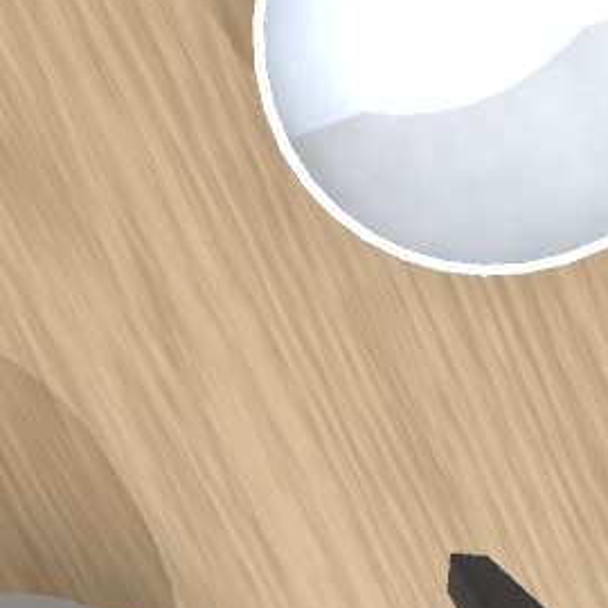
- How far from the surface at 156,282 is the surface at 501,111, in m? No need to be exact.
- 0.13 m.
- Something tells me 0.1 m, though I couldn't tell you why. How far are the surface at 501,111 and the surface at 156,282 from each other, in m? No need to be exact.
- 0.13 m.
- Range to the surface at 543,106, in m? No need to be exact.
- 0.25 m.
